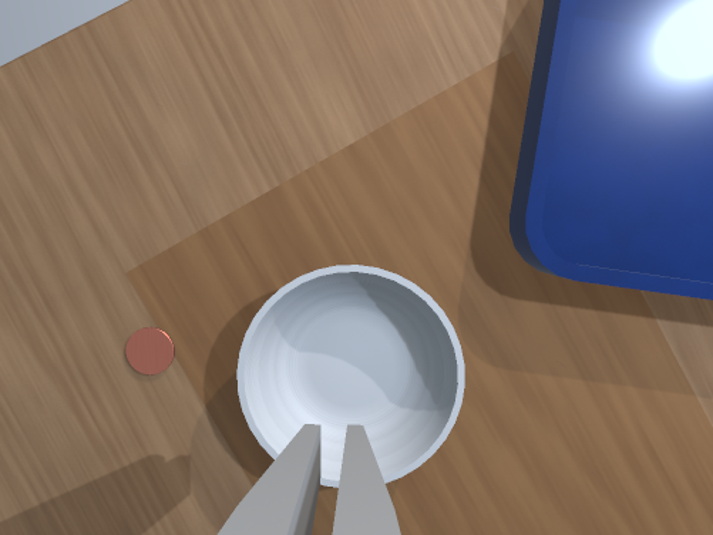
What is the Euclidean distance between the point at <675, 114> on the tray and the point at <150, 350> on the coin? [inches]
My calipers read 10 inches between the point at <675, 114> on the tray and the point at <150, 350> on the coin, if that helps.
It comes to 10 inches.

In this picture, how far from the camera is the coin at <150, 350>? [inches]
9.4 inches from the camera.

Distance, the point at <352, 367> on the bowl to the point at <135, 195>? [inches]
4.9 inches

